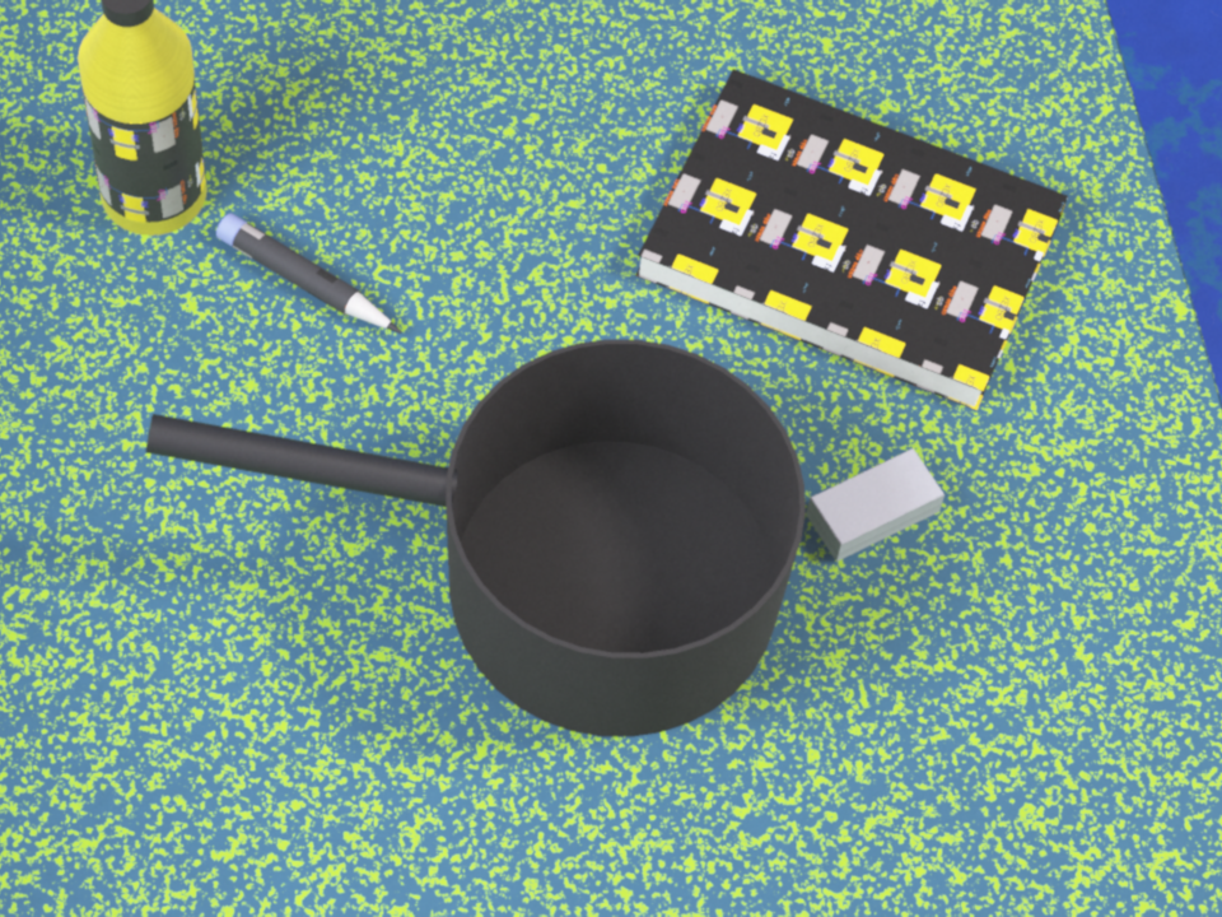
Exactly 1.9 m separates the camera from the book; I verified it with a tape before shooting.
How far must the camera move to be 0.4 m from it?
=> 1.5 m
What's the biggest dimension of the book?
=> 0.22 m
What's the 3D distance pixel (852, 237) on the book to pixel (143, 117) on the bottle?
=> 0.44 m
